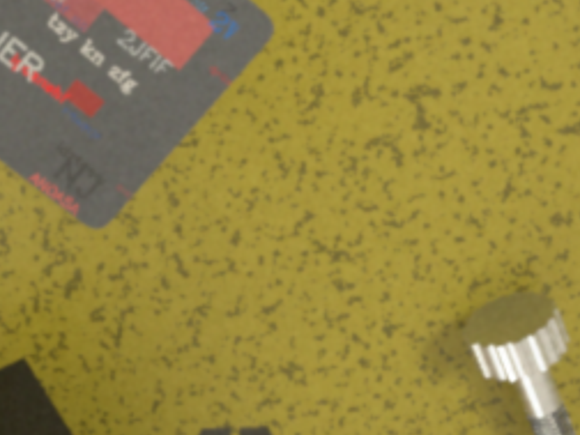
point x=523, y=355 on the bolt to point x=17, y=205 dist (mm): 101
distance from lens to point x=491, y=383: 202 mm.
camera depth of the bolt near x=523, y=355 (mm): 180
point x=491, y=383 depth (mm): 202
